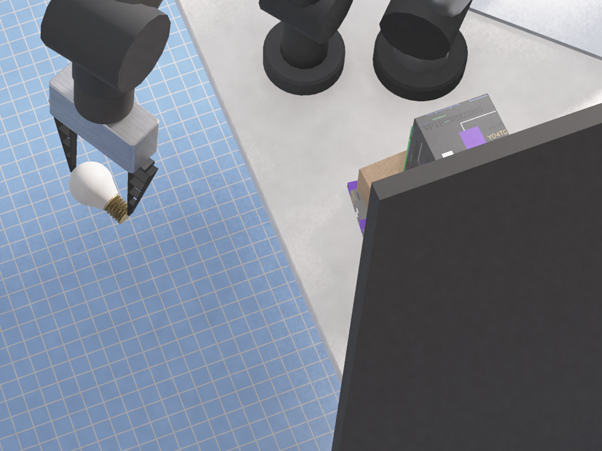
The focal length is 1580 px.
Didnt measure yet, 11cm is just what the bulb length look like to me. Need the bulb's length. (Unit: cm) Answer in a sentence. It's about 8cm long.
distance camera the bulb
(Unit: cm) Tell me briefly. 181cm or so.
